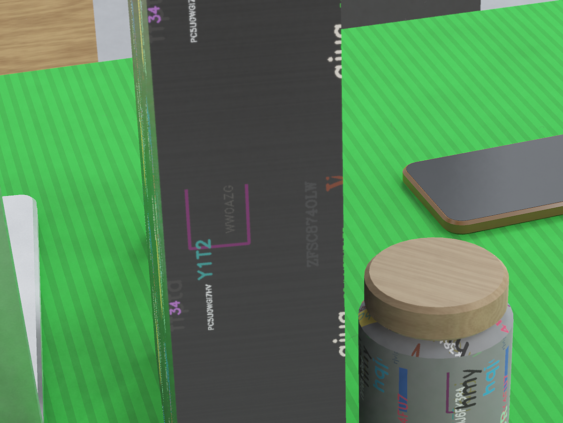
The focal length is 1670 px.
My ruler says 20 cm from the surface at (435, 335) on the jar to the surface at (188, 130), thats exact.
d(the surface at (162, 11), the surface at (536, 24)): 79.6 cm.
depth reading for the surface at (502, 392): 74.6 cm.
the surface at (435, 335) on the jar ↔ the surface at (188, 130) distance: 20 cm.
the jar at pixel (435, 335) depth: 71.6 cm.
